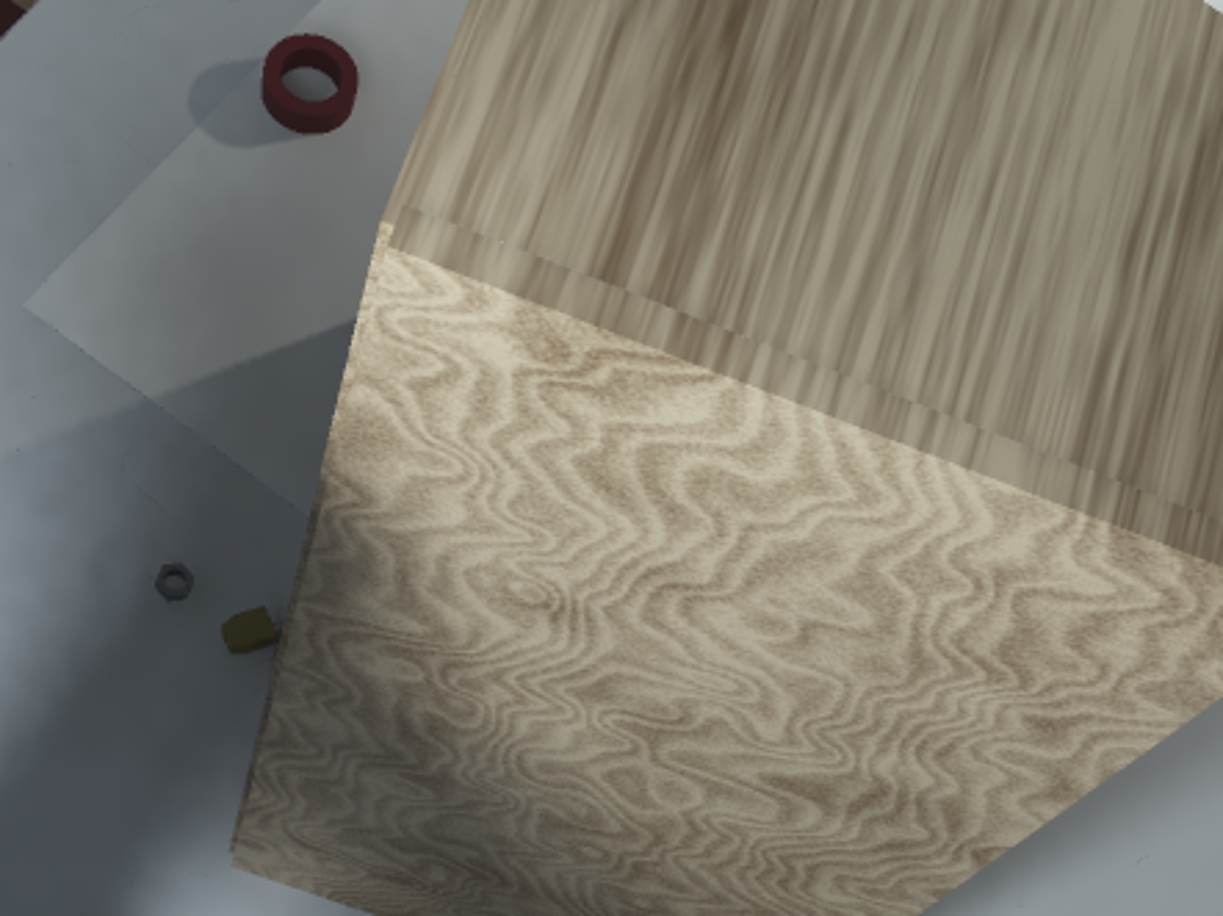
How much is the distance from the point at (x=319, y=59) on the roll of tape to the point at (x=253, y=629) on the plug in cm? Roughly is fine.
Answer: approx. 32 cm
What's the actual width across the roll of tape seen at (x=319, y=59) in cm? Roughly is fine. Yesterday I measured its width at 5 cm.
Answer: 5 cm
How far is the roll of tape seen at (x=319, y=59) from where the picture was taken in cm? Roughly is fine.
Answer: approx. 138 cm
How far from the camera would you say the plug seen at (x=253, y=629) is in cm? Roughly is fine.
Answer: approx. 126 cm
